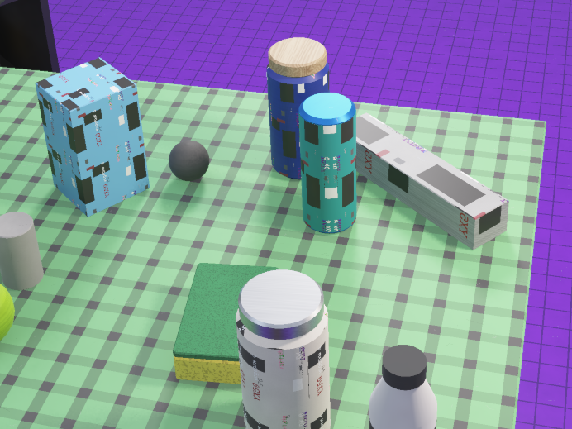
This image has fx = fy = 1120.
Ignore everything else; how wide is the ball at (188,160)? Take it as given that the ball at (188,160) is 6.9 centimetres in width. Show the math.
Physical size = 6.9 cm (your figure)
Answer: 6.9 cm
